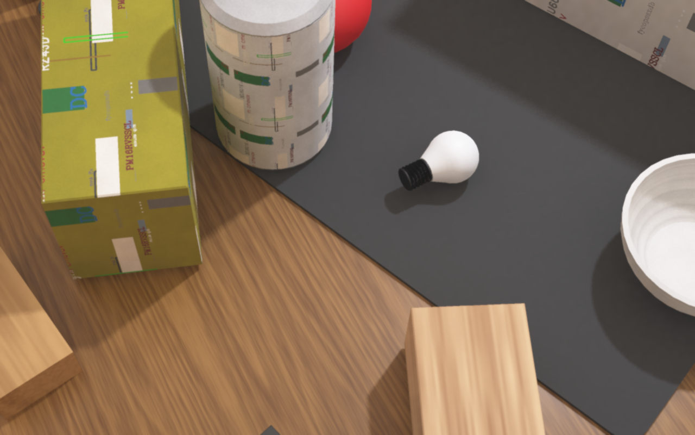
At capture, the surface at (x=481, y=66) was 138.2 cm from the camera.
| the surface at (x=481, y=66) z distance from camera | 138.2 cm |
